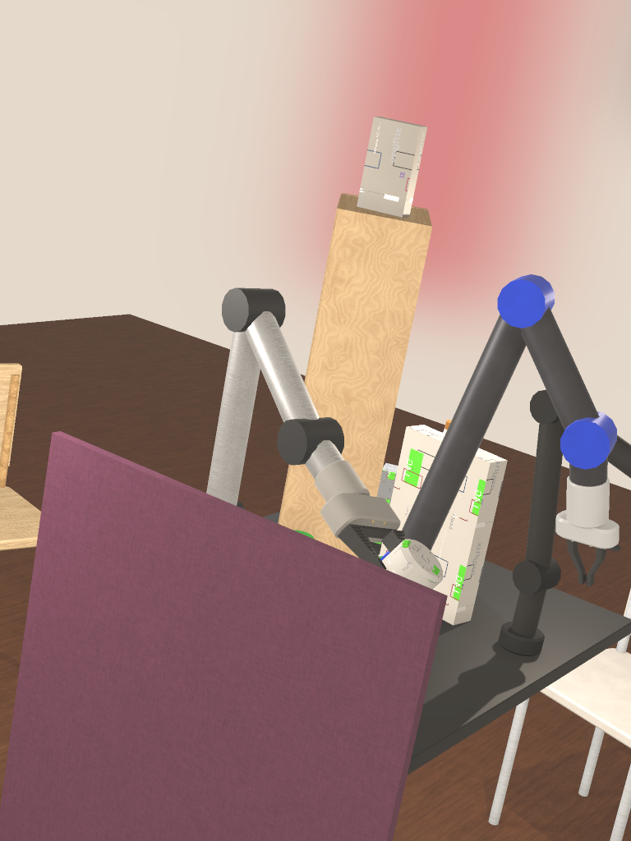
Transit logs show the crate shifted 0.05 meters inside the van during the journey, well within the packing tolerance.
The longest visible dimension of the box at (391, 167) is 0.17 meters.
